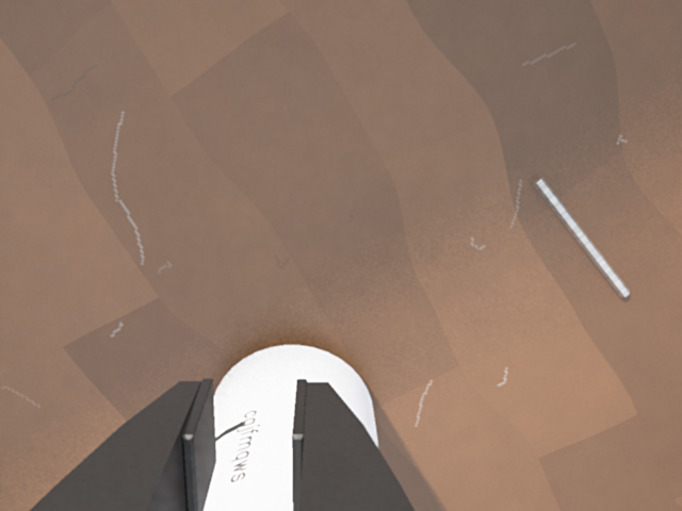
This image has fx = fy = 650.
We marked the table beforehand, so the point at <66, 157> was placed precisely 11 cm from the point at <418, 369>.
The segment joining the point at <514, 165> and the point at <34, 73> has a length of 12 cm.
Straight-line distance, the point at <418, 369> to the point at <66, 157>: 11 cm.
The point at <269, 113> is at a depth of 16 cm.
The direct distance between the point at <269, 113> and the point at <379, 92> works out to 3 cm.
